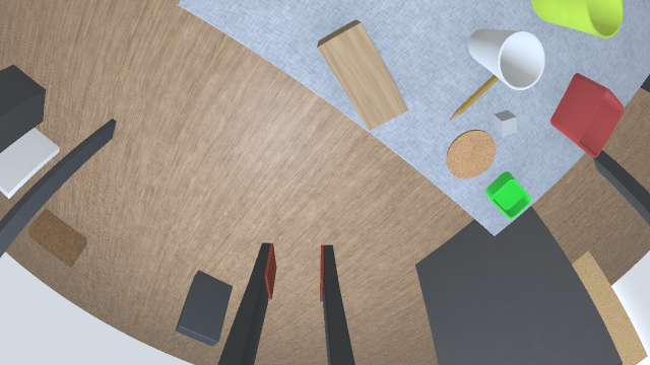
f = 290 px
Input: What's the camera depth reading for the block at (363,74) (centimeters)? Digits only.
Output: 30.1
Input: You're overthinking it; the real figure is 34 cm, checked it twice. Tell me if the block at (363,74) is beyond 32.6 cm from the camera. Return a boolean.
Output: true
